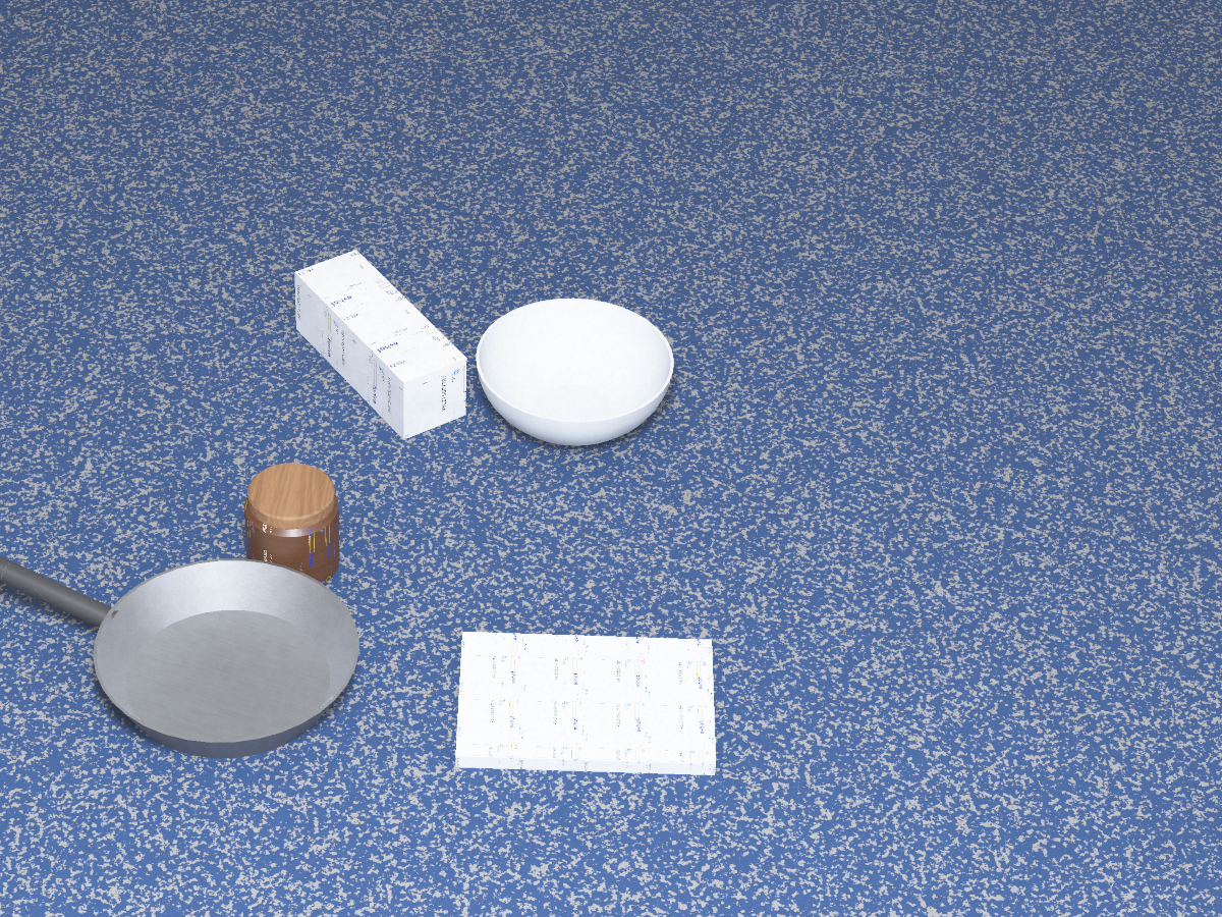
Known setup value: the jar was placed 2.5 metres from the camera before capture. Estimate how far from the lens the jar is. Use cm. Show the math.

Distance = 250.0 cm (your figure)
No estimate is needed, so the answer is 250.0 cm.
